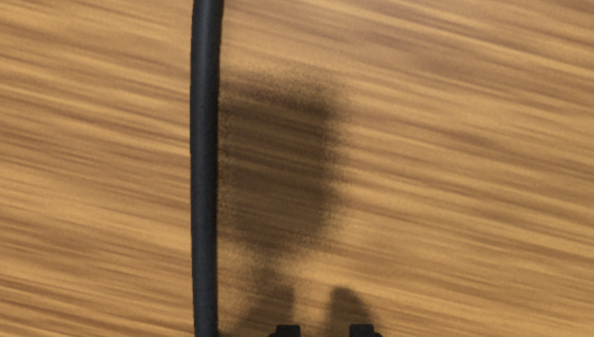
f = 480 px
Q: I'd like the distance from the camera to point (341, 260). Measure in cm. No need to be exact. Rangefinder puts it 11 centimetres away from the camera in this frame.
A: The depth is 11 centimetres.
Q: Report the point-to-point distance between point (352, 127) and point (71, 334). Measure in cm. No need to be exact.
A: Straight line: 9 centimetres.
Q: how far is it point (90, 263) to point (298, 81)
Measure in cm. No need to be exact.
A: Straight line: 7 centimetres.
